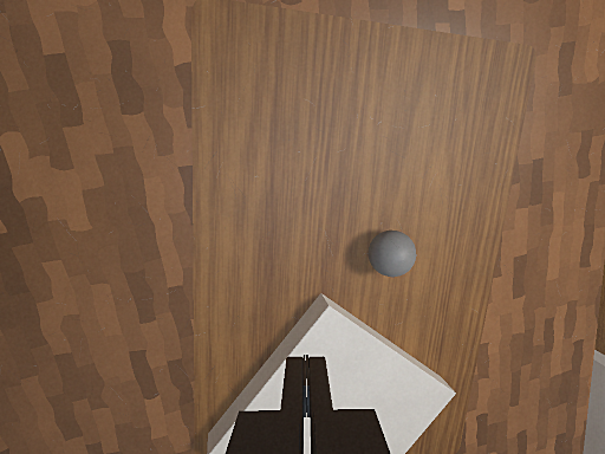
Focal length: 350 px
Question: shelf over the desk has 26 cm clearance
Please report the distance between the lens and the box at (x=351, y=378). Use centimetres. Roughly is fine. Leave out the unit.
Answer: 45

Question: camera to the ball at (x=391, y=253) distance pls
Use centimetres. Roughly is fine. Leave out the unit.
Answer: 40

